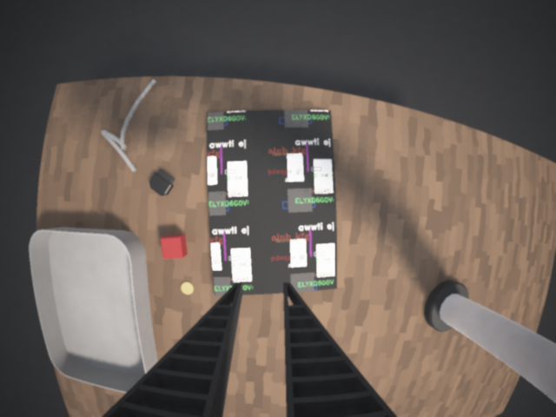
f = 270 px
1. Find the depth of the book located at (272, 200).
approx. 353mm
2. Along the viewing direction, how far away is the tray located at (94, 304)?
approx. 341mm
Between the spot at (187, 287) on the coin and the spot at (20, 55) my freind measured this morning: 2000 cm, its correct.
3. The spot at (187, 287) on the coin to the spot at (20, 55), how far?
Roughly 1975mm. The 2000 cm figure must have the wrong number or unit.
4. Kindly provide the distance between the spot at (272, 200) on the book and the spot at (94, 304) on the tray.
approx. 324mm
